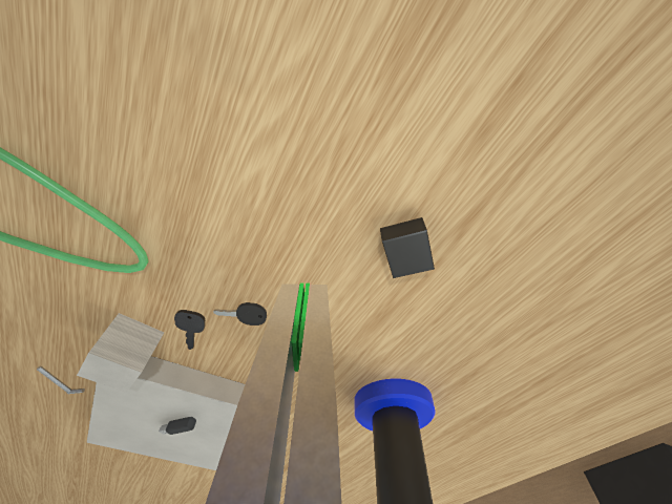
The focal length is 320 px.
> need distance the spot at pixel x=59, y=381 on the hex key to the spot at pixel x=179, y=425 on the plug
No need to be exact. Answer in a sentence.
That's roughly 6 inches.
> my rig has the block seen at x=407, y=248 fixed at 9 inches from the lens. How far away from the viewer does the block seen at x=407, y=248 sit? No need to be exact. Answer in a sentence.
I'll go with the given 9 inches.
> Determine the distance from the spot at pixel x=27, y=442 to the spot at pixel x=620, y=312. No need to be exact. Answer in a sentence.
I get 32 inches.
